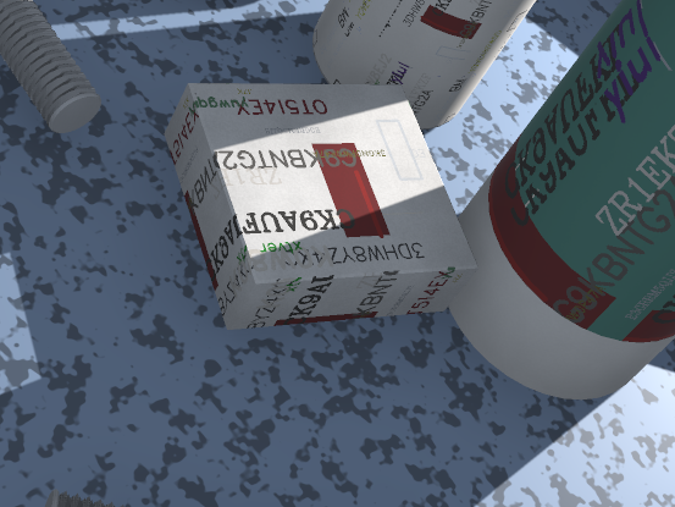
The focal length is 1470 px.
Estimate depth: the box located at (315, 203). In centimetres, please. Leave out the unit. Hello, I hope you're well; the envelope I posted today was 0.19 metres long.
48.9

